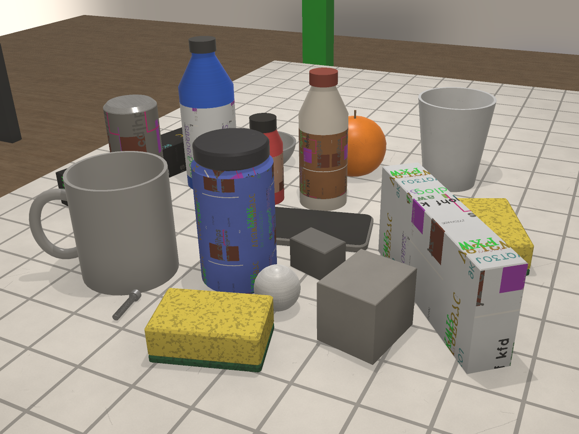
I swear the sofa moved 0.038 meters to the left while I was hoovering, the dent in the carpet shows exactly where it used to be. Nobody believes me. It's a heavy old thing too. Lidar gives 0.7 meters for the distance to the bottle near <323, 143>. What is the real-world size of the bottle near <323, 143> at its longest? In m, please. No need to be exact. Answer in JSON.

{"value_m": 0.16}

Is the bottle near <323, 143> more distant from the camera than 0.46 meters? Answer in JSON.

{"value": true}

